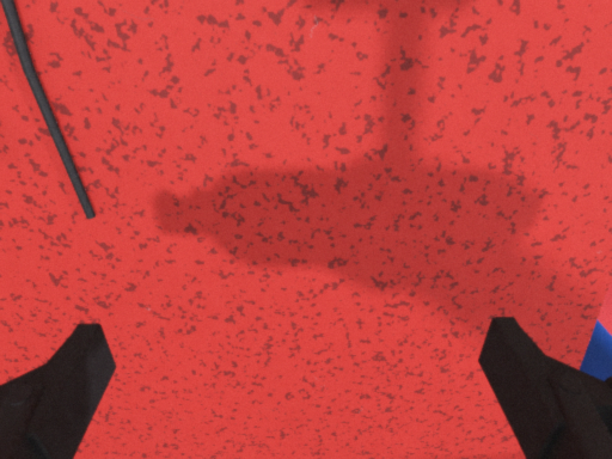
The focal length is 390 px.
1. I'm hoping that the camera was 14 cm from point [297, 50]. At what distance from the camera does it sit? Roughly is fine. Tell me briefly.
I'd say 15 cm.
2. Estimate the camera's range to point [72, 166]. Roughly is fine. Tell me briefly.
It's 18 cm away.
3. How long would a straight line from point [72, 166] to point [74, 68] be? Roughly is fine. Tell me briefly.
approx 4 cm
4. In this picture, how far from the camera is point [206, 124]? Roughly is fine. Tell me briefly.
About 17 cm.
